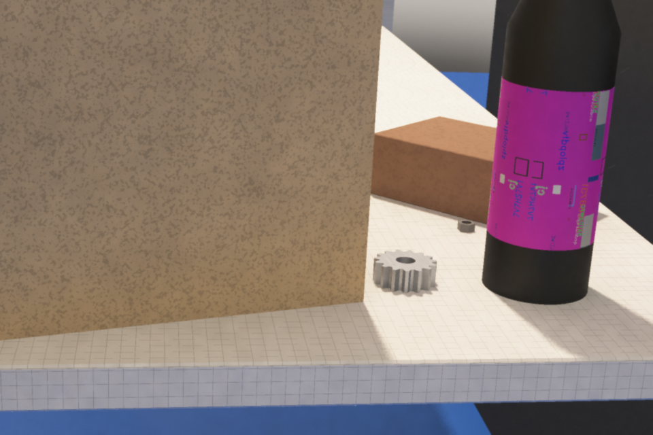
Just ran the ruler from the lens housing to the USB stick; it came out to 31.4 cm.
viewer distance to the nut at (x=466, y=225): 92.5 cm.
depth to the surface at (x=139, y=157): 68 cm.
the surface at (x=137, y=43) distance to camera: 65.8 cm.
